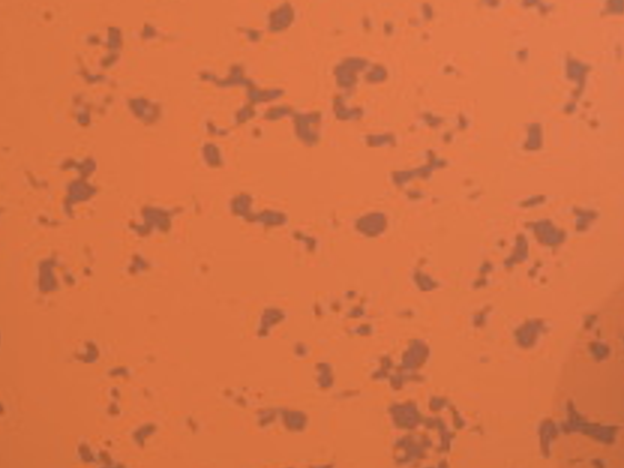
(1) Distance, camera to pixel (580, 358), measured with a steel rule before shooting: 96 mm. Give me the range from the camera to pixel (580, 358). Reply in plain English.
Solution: 96 mm.
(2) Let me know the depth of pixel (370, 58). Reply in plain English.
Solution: It's 92 mm away.
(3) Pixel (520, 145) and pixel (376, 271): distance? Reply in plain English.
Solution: It comes to 21 mm.
